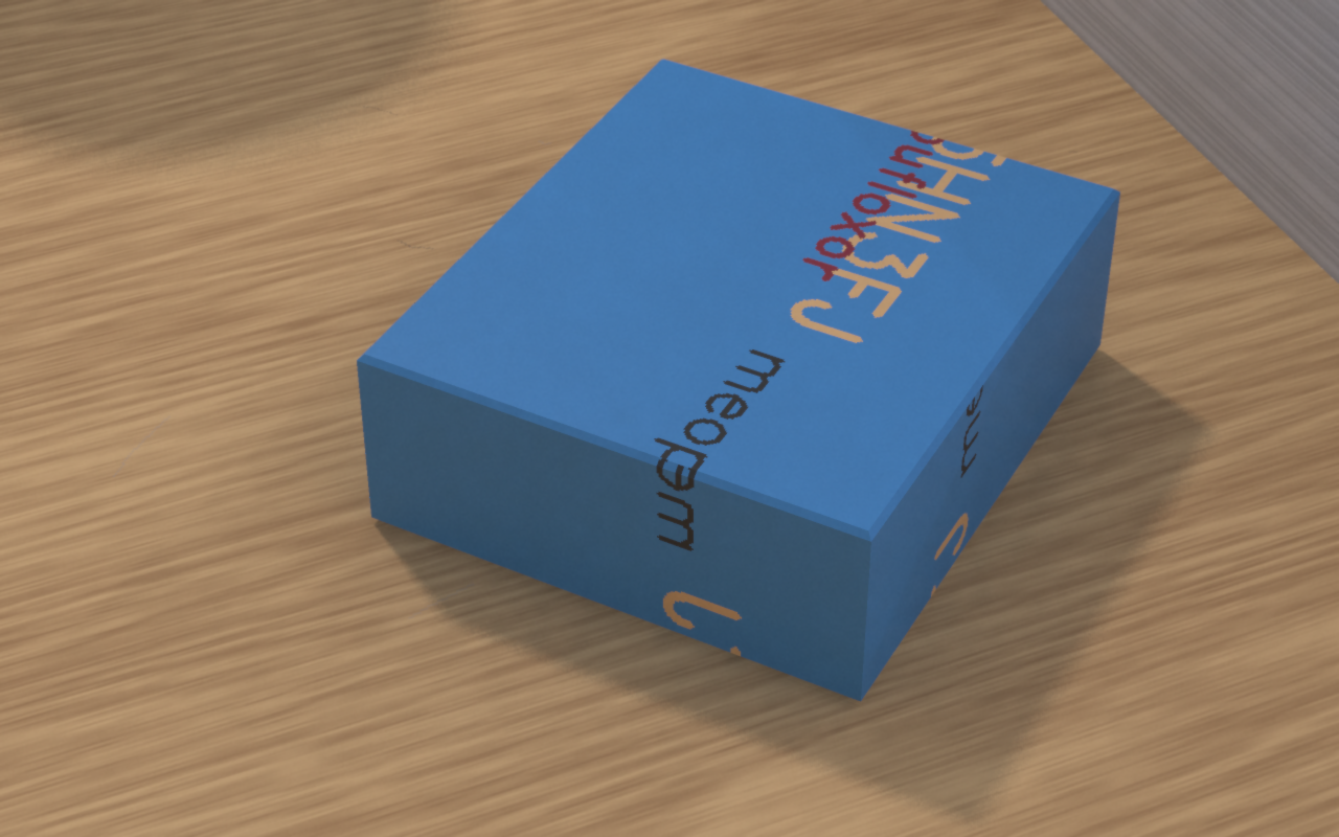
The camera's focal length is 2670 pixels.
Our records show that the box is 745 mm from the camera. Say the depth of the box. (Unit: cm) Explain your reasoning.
Depth: about 74.5 cm (your figure)
No estimate is needed, so the answer is 74.5 cm.
